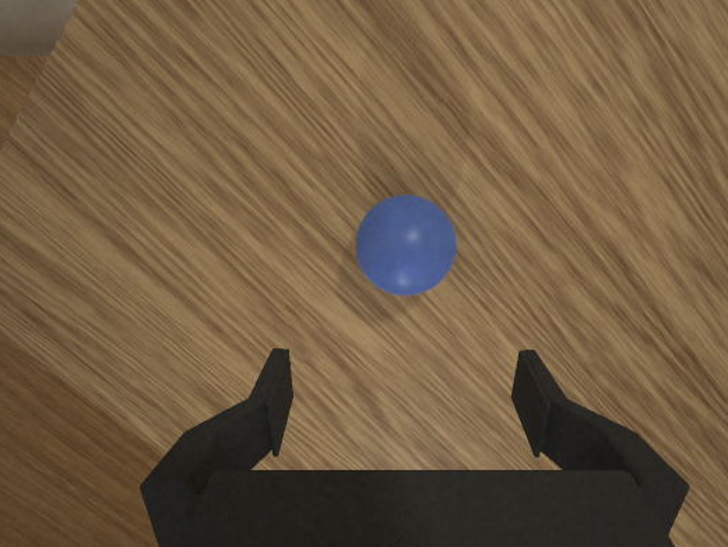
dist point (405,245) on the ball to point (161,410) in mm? 345 mm.
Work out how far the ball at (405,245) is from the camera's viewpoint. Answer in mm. 256 mm.
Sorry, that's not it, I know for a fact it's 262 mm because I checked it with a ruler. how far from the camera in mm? 262 mm.
